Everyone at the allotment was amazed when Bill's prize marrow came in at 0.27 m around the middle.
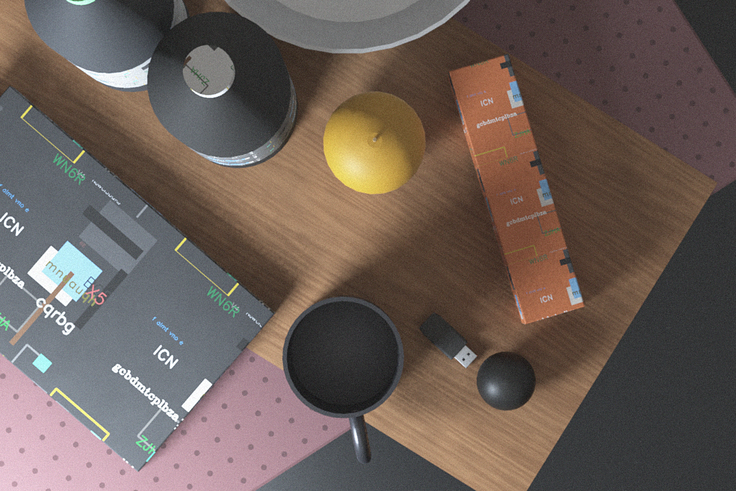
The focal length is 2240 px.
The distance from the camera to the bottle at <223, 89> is 1.33 m.
